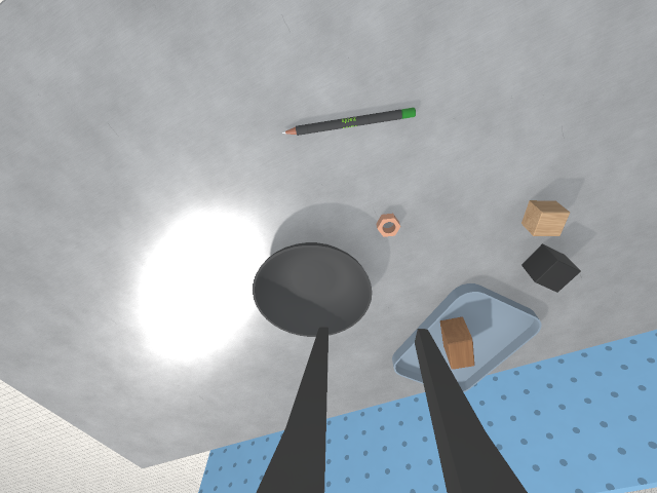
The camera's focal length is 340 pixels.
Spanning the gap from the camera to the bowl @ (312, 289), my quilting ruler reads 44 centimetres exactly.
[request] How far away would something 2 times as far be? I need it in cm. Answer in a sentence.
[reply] Going by the figure you gave, it's 88 centimetres.
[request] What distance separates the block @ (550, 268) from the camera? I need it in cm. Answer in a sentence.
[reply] The camera is 38 centimetres from the block @ (550, 268).
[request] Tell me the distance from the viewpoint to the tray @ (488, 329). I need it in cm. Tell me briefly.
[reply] 48 centimetres from the camera.
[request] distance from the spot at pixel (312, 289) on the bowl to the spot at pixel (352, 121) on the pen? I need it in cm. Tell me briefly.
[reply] 21 centimetres
